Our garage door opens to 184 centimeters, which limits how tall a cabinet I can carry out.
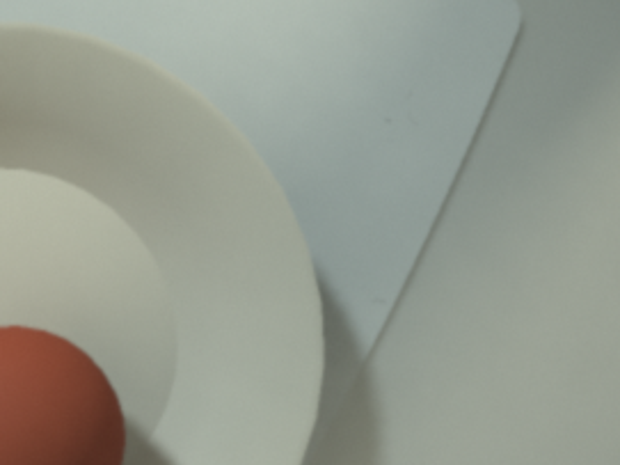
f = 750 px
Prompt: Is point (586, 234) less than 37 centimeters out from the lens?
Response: Yes.

